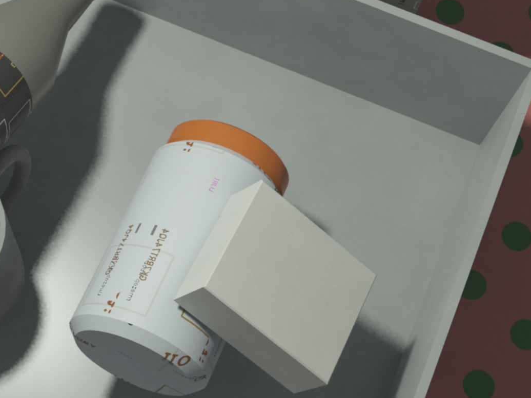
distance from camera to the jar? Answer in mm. about 629 mm
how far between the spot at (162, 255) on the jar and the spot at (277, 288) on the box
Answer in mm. about 64 mm
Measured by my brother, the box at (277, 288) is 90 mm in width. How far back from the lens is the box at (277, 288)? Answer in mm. about 611 mm
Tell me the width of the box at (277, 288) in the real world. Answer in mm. 90 mm
